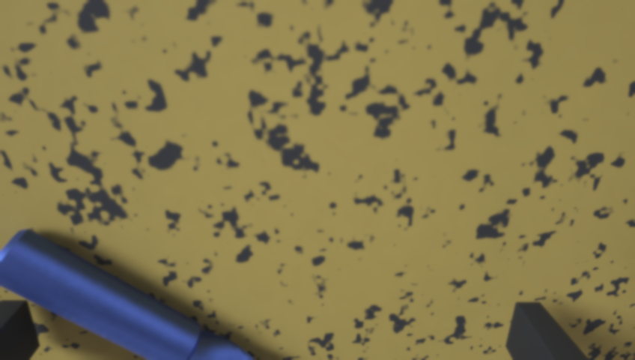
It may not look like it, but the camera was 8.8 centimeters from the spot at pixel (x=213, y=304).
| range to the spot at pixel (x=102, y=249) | 8.1 centimeters |
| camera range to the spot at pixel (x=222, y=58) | 6.8 centimeters |
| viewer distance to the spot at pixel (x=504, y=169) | 7.9 centimeters |
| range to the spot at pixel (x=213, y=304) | 8.8 centimeters |
